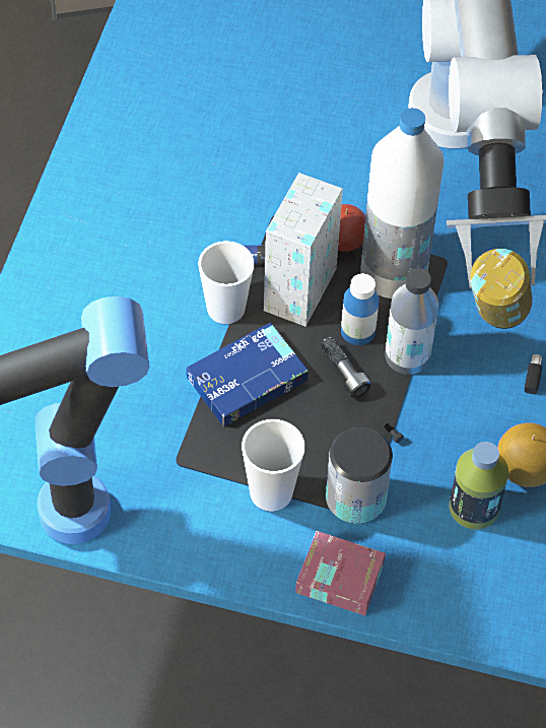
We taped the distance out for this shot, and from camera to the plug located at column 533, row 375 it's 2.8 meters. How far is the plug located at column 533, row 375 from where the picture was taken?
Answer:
2.8 meters.
